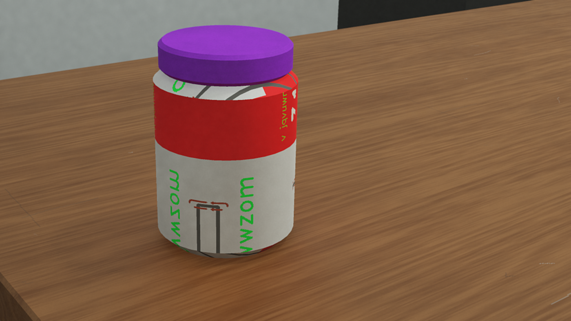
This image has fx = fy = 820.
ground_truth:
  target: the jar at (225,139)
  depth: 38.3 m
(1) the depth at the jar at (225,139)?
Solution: I think there's been a mix-up: it looks like 38.3 cm, not 38.3 m.
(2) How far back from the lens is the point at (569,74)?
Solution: 75.7 cm
